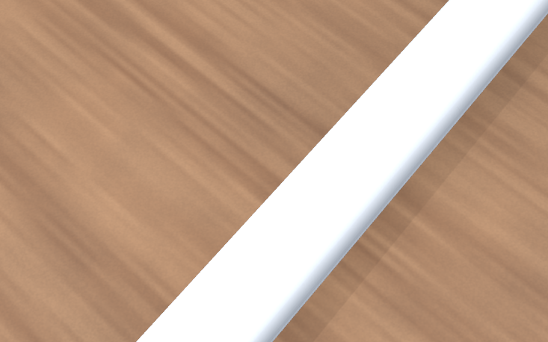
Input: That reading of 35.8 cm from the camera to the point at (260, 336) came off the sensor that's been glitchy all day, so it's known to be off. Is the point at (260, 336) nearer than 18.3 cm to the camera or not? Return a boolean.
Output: false
